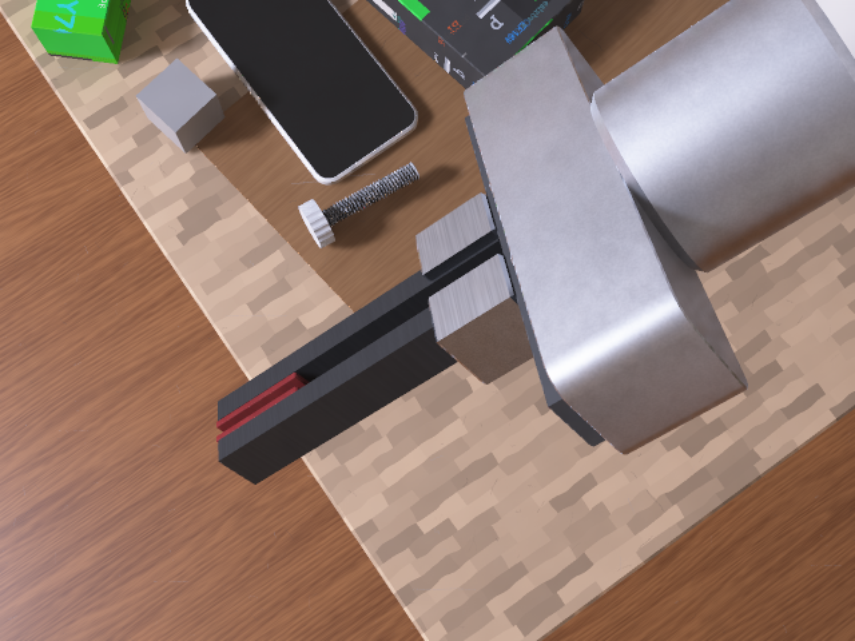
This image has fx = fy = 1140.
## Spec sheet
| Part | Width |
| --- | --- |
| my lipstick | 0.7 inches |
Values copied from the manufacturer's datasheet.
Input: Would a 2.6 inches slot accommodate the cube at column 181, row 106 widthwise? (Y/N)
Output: Y
